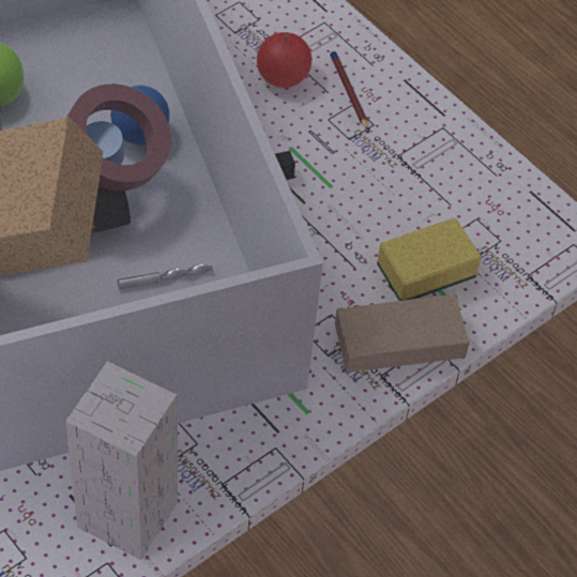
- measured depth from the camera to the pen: 1.9m.
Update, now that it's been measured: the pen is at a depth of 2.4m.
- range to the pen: 2.4m.
